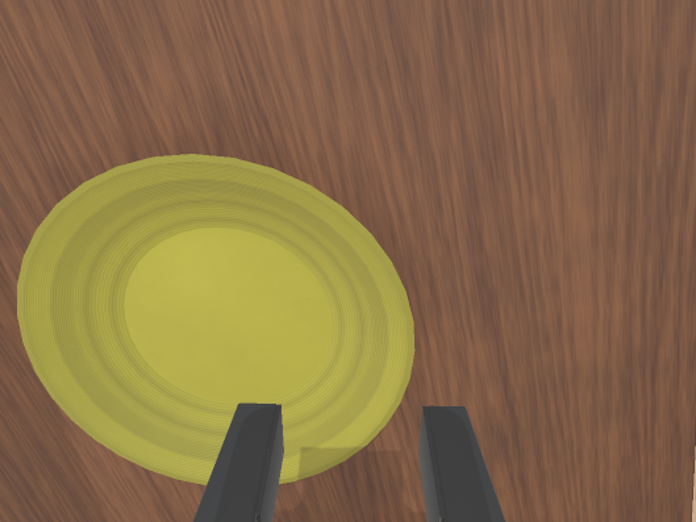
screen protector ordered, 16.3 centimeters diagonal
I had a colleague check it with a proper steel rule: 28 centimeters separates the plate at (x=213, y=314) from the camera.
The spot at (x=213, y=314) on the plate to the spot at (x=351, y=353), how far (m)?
0.079 m.

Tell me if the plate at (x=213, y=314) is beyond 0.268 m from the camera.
Yes.

